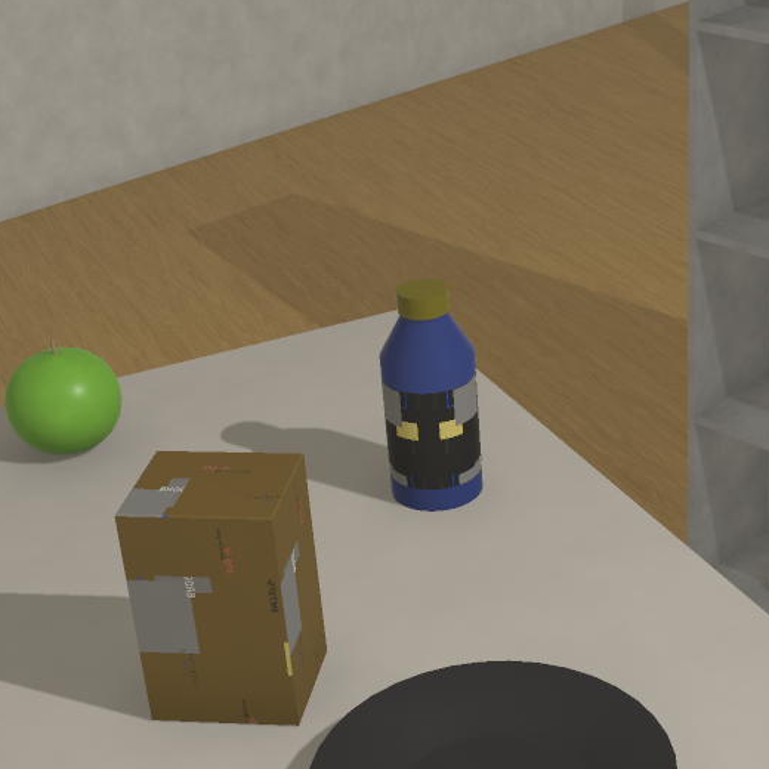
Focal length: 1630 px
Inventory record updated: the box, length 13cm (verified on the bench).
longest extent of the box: 13cm.
